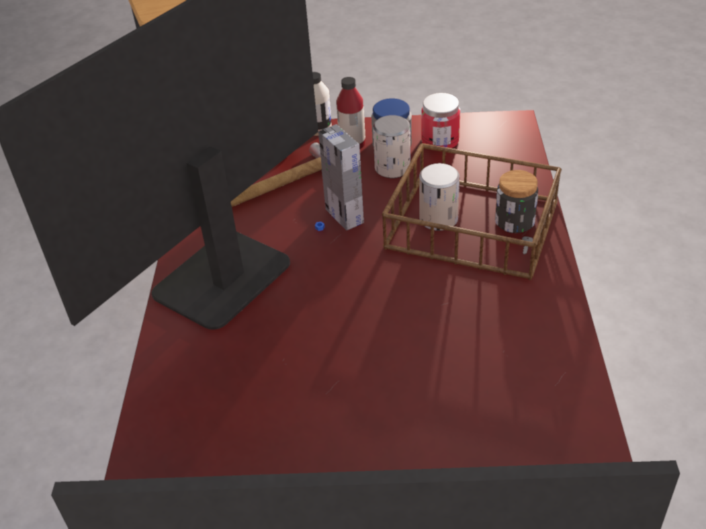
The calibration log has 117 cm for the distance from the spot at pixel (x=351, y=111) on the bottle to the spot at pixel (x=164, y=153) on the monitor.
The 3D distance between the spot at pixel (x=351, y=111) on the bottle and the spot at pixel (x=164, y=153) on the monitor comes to 117 cm.
